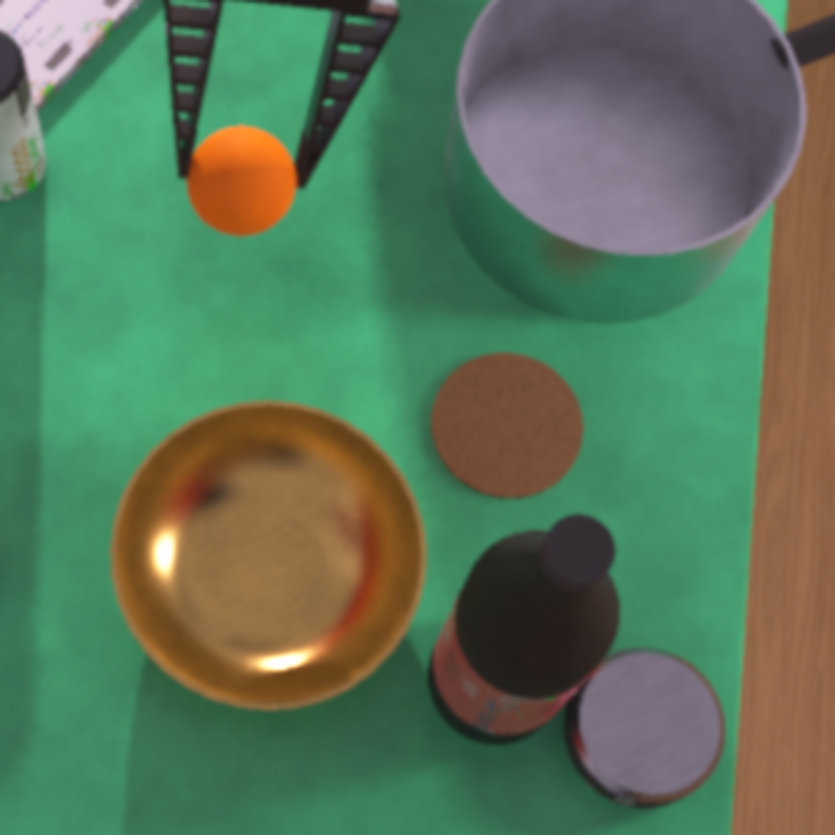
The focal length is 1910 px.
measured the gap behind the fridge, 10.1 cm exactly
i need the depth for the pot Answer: Around 122 cm.
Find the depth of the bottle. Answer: Around 88.2 cm.
